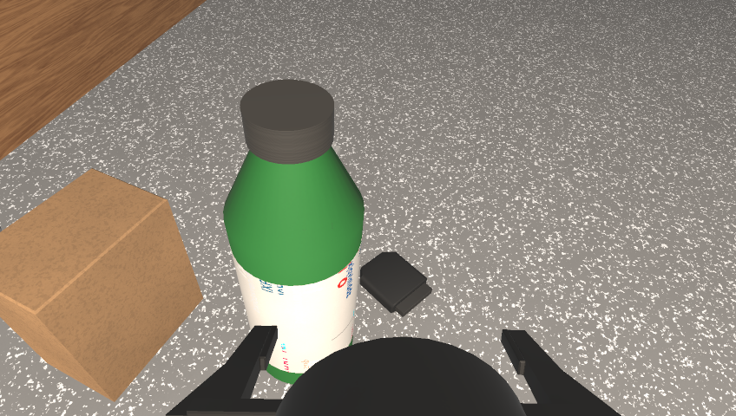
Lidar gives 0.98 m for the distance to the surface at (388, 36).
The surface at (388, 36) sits 0.98 m from the camera.
